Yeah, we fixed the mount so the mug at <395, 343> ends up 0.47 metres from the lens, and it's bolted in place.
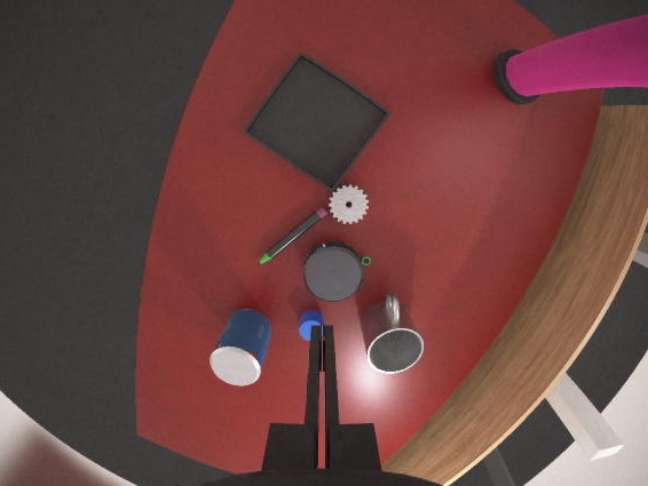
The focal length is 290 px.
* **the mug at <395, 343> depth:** 0.47 metres.
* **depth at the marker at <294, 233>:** 0.411 metres.
